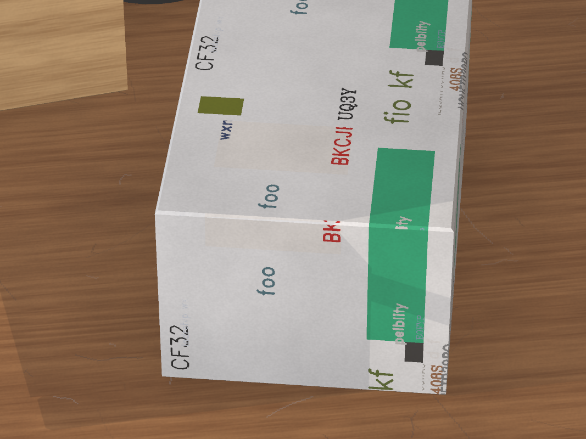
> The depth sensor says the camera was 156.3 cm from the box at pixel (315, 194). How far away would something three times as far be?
468.9 cm.
